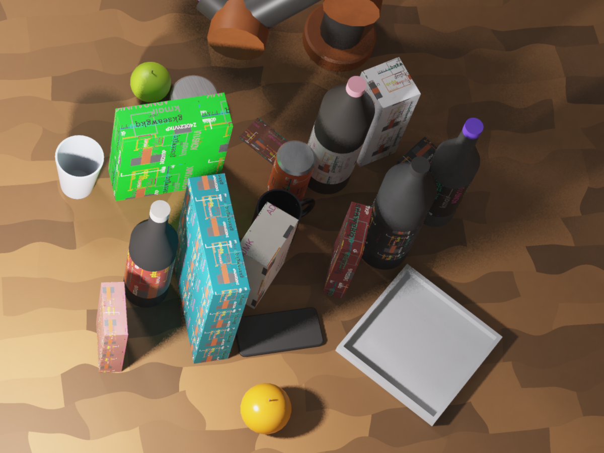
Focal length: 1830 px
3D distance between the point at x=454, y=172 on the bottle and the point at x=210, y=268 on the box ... 1.6 ft
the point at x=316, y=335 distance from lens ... 9.9 ft
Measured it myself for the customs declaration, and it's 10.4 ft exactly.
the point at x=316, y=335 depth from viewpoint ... 10.4 ft
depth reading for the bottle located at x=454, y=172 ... 10.2 ft
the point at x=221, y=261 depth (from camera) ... 9.4 ft
